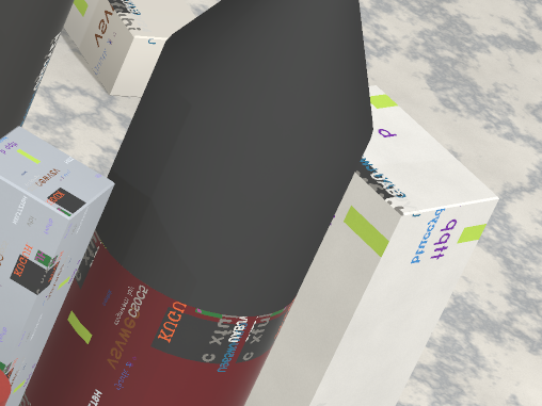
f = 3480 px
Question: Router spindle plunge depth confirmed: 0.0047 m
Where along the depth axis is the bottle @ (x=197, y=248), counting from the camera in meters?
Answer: 1.33

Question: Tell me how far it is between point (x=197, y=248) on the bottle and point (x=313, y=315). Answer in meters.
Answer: 0.19

